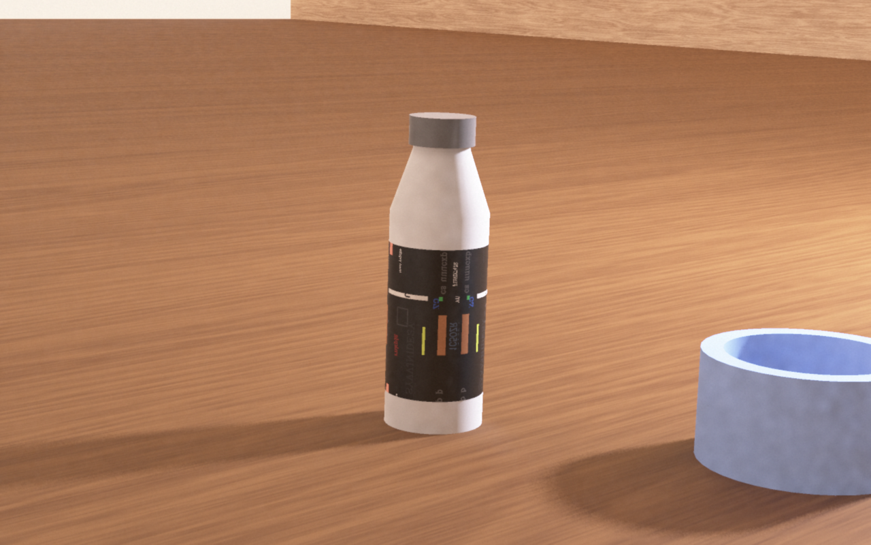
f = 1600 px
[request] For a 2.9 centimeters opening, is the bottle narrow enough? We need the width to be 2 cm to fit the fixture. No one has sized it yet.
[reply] Nope.
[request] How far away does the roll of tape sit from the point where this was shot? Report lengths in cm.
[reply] 65.4
